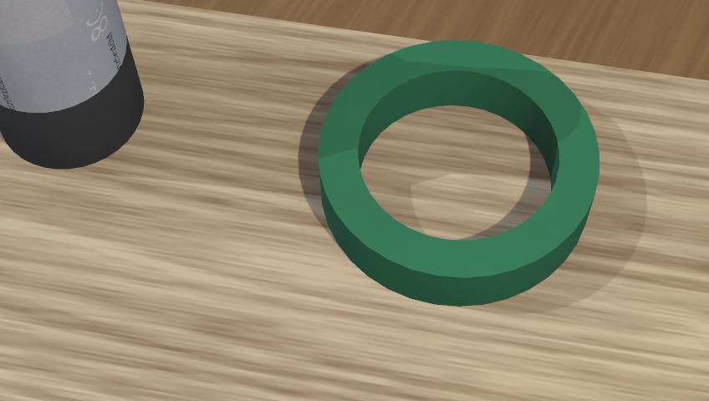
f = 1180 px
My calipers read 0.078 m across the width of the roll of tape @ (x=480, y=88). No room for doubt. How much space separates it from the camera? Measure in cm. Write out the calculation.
Physical size = 7.8 cm (given)
Edges: (319, 173), (599, 173)
Size in pixels = 599 − 319 = 280 px
Distance from the camera = focal length × physical size / size in pixels = 1180 × 7.8 / 280 = 32.9 cm
